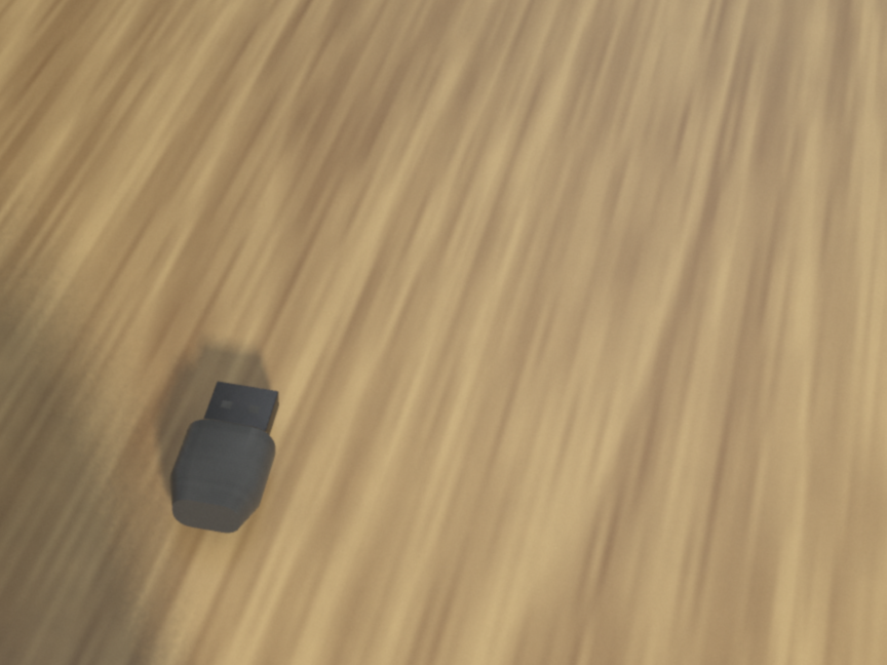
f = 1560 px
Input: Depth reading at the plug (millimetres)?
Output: 276 mm.
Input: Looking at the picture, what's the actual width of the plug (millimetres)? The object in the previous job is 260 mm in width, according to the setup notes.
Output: 17 mm.
